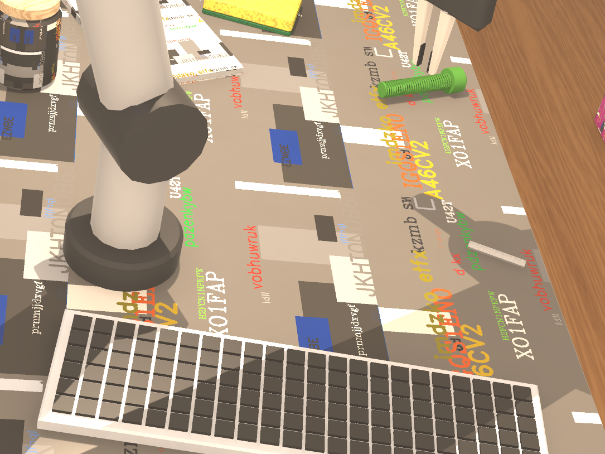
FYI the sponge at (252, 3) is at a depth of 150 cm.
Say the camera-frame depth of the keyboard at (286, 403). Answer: 103.7 cm
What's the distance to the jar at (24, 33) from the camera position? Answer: 126.7 cm
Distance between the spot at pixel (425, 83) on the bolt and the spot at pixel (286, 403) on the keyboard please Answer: 53.5 cm
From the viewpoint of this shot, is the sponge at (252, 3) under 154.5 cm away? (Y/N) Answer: Y
